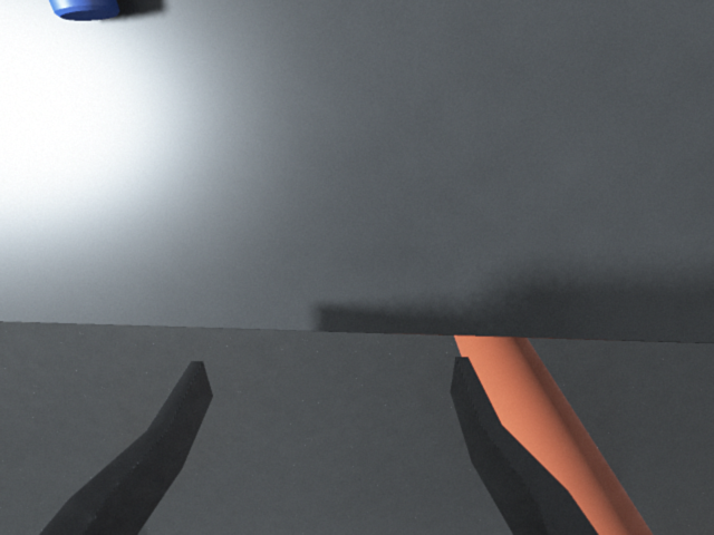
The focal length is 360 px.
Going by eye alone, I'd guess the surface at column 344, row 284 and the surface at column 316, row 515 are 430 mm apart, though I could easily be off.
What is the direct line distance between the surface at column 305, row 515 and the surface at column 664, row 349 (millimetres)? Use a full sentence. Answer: Measured point to point, the surface at column 305, row 515 and the surface at column 664, row 349 are 1429 mm apart.
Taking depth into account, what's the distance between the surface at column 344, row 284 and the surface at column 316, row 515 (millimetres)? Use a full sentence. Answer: Between the surface at column 344, row 284 and the surface at column 316, row 515, the distance is 1679 mm.
